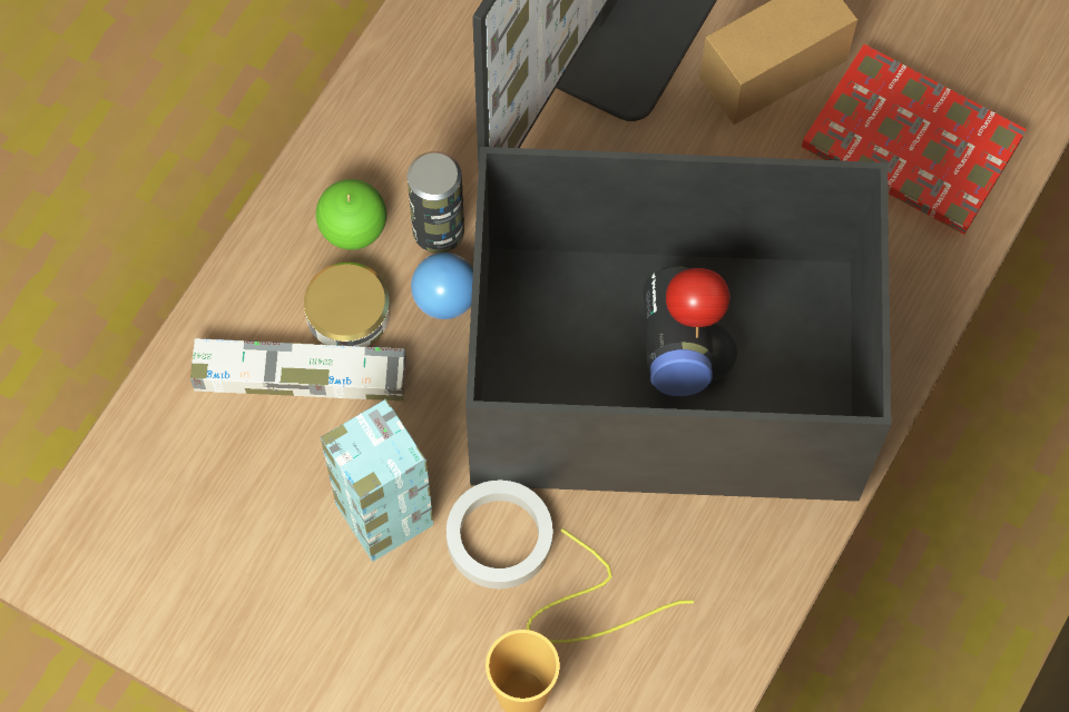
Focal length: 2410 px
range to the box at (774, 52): 244 cm
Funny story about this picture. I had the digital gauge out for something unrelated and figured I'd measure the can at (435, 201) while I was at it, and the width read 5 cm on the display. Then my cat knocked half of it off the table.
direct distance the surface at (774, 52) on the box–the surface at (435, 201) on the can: 38 cm
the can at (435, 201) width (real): 5 cm
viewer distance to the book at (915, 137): 244 cm
